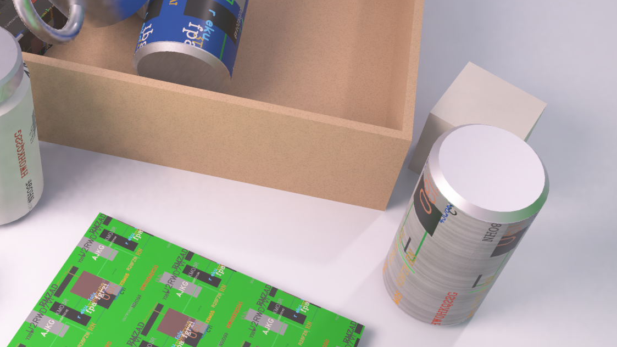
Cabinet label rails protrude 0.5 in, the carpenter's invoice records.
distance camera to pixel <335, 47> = 26.8 in.
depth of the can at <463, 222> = 18.2 in.
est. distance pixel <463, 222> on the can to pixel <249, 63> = 9.9 in.
